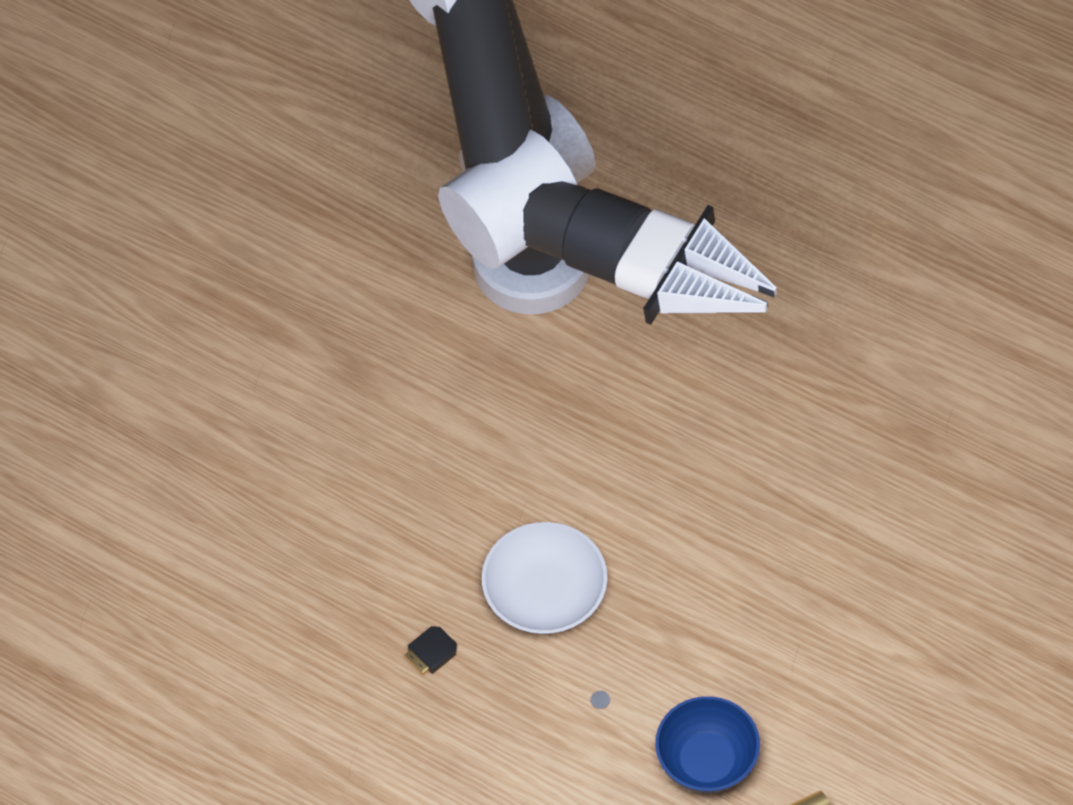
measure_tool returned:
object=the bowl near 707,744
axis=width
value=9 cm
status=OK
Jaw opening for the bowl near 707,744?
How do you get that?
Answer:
Physical size: about 9.0 cm (given)
No estimate is needed, so the answer is 9.0 cm.
